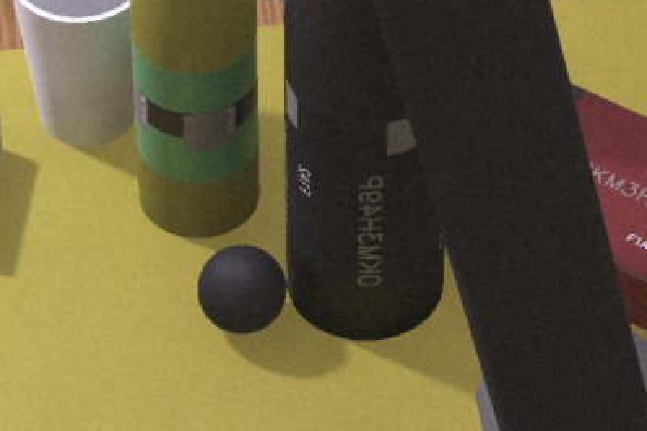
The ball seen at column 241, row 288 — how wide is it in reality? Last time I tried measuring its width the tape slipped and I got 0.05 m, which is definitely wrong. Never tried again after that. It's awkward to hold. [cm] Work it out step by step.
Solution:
Depth ≈ 189.5 cm
Edges: (210, 257), (272, 319)
Size in the image = √((272 - 210)² + (319 - 257)²) = 88 px
Focal length ≈ 3990 px
Actual size = depth · size in the image / focal length = 189.5 · 88 / 3990 = 4.2 cm
